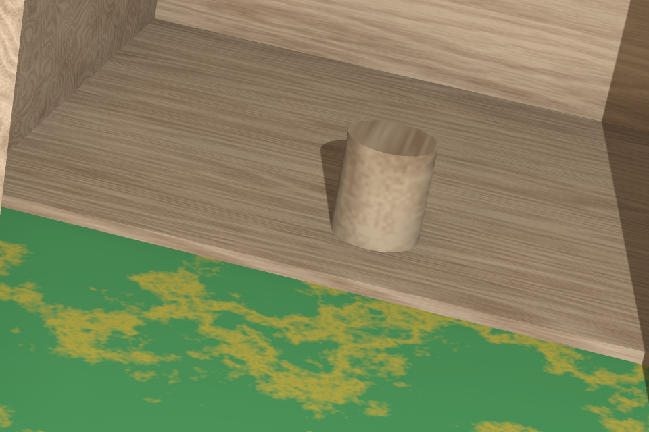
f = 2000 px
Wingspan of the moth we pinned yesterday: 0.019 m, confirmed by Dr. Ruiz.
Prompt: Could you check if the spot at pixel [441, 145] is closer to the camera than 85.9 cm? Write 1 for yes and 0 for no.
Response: 0

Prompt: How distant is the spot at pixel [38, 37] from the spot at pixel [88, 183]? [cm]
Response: 7.7 cm

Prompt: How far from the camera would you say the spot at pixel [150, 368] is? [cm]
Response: 78 cm

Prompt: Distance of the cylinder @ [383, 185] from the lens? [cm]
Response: 89.3 cm

